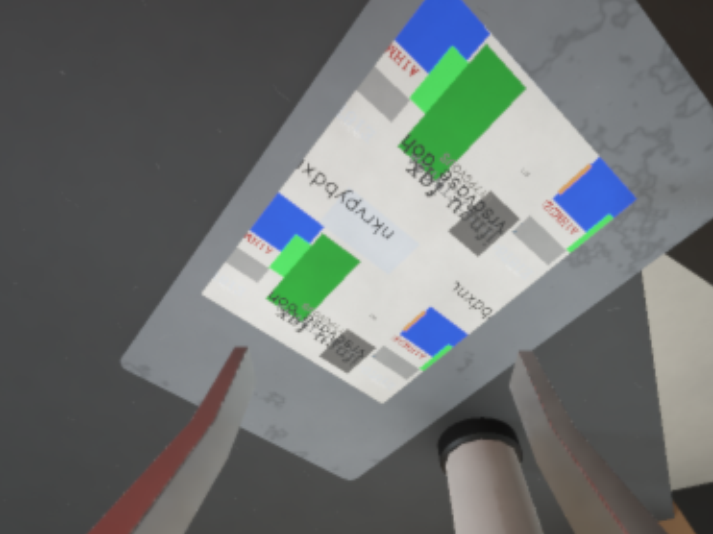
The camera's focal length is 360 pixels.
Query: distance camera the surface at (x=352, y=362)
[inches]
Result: 14.1
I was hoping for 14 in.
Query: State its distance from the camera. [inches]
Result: 14.1
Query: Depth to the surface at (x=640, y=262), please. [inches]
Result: 11.1
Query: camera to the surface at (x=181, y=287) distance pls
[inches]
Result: 12.9
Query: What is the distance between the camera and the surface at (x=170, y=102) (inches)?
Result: 10
